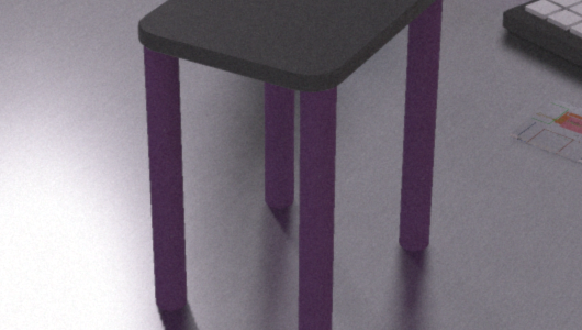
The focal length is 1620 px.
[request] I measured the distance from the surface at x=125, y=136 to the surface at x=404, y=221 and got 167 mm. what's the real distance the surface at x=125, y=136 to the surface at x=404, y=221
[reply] 167 mm
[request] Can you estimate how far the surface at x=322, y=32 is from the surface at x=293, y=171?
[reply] 146 mm
